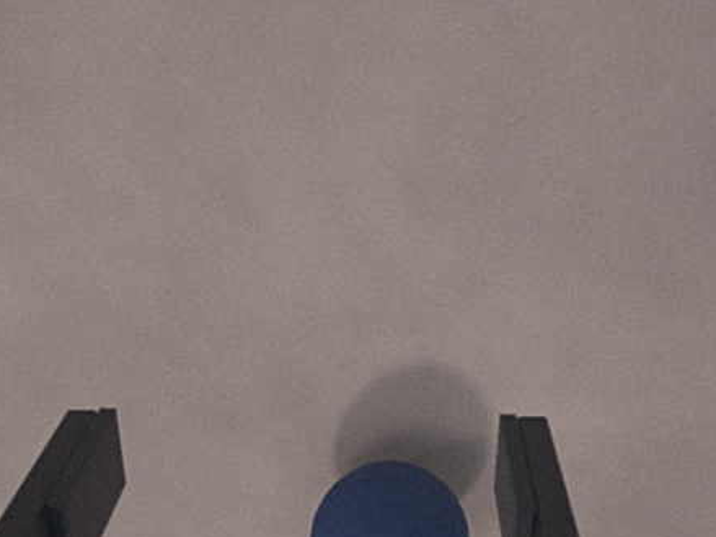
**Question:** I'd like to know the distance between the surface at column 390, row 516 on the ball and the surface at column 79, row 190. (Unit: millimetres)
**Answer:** Around 105 millimetres, point to point.

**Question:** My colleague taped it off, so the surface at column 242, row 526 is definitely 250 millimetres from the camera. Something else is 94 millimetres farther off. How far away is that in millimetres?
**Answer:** That would be 344 millimetres.

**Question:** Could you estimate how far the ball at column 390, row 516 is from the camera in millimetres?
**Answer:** 207 millimetres.

